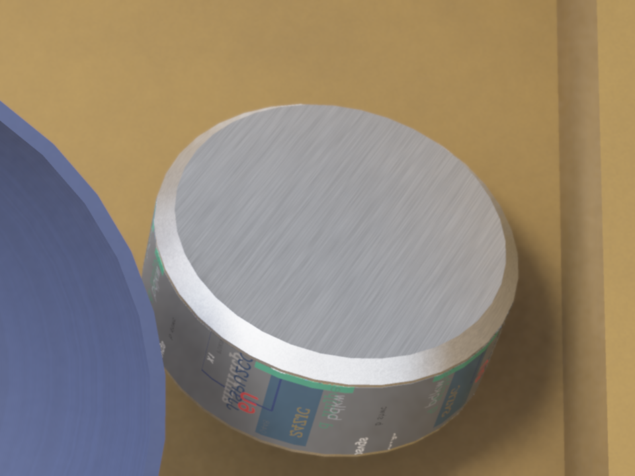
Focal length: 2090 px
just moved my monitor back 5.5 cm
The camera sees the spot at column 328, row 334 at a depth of 45.4 cm.
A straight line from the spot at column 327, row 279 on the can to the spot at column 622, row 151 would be 7.1 cm long.
